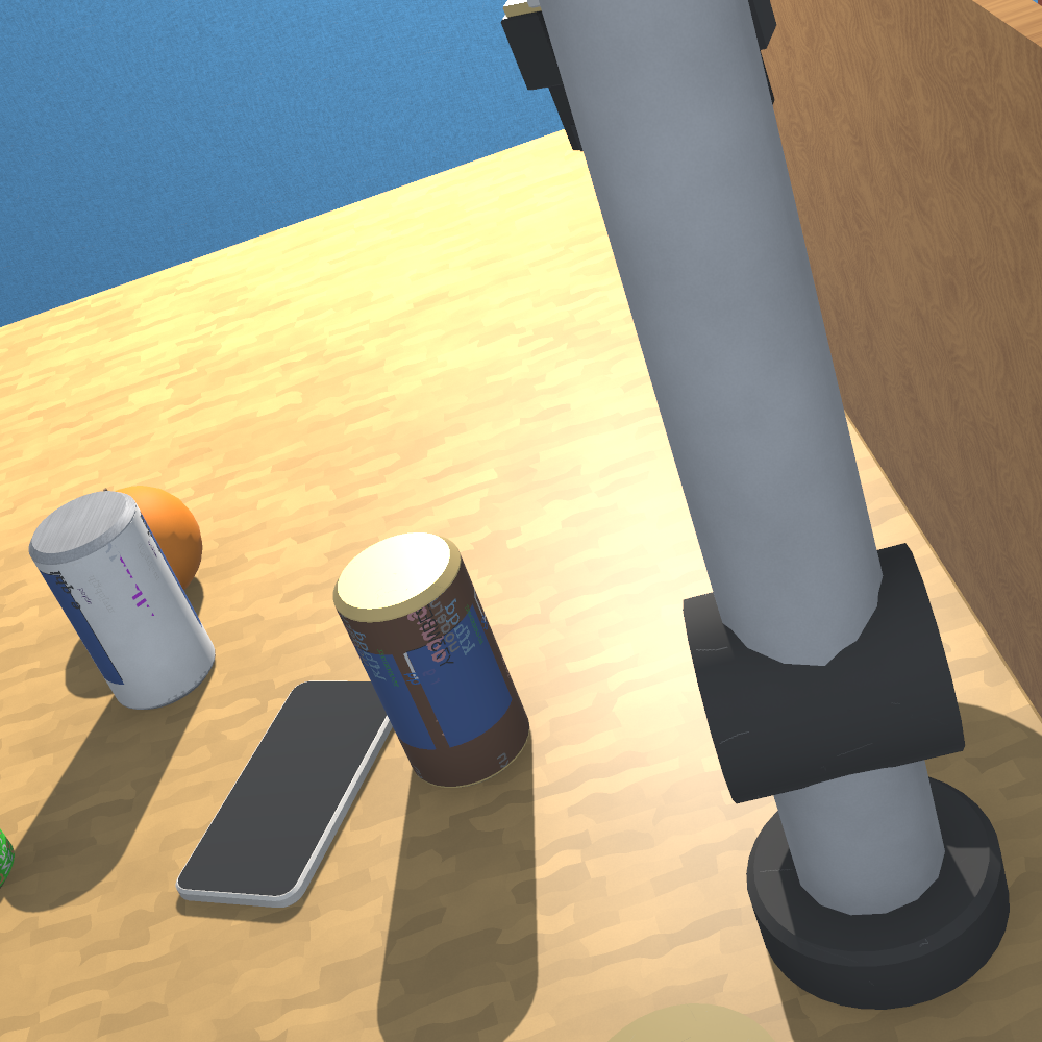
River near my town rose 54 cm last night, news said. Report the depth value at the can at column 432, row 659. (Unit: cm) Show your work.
Physical size ≈ 13.2 cm
Opposite edges: (380, 542), (488, 778)
Size in pixels = √((488 - 380)² + (778 - 542)²) = 260 px
Focal length ≈ 1560 px
Depth = focal length · physical size / size in pixels = 1560 · 13.2 / 260 = 79.2 cm
